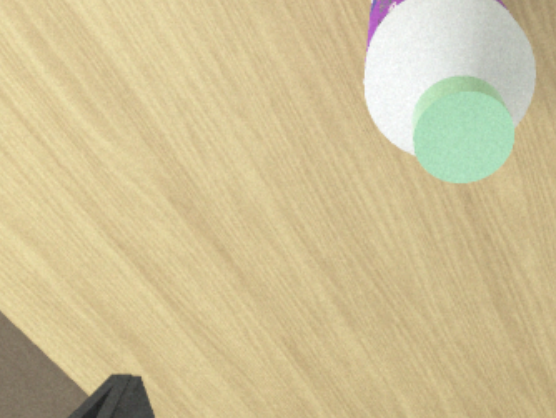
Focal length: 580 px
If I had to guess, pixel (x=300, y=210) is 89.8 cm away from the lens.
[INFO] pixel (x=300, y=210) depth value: 36.7 cm
